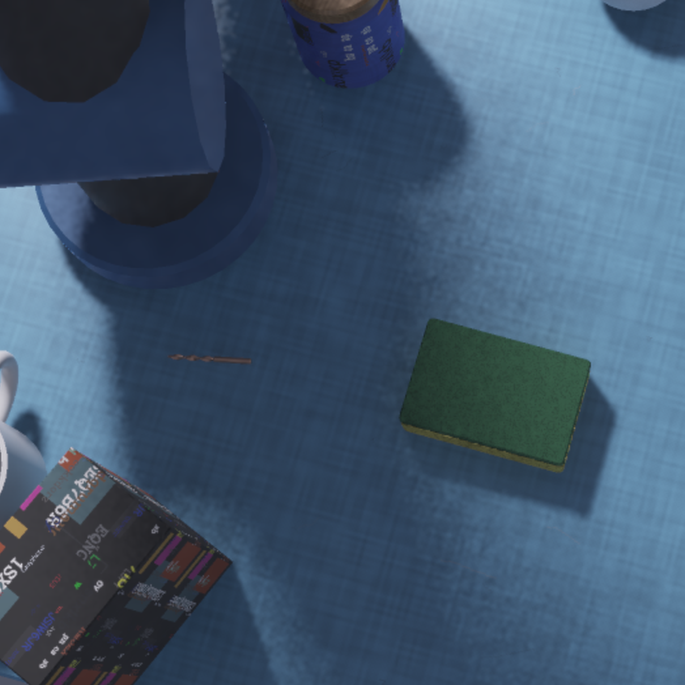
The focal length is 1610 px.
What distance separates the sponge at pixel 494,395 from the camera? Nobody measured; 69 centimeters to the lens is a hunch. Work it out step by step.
Real span ≈ 6.7 cm
Edges: (479, 450), (509, 339)
Apparent span = √((509 − 479)² + (450 − 339)²) = 115 px
Depth = focal length × real span ÷ apparent span = 1610 × 6.7 ÷ 115 = 93.8 cm
